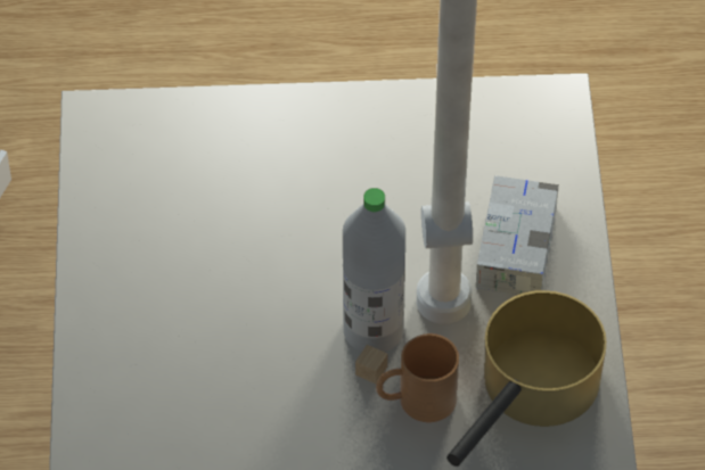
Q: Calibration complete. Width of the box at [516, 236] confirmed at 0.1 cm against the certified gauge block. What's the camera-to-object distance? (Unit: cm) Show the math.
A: 0.1 cm can't be right, so I'll go by the picture.
True size ~ 9.7 cm
Endpoints: (484, 230), (550, 242)
Size in pixels = sqrt((550 - 484)**2 + (242 - 230)**2) = 67 px
Focal length ~ 2730 px
Depth = focal length * true size / size in pixels = 2730 * 9.7 / 67 = 395.2 cm
